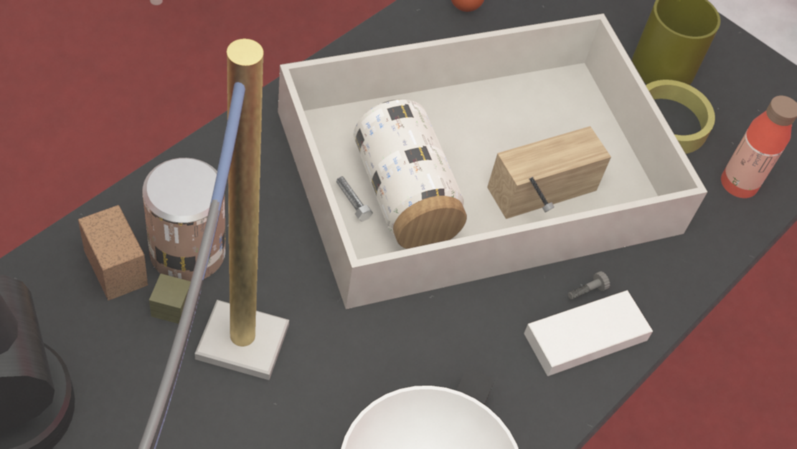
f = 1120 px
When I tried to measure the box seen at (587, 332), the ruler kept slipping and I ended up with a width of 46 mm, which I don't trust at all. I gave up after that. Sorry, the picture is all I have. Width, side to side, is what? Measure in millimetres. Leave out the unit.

54

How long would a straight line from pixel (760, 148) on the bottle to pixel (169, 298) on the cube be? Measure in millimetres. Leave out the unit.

627

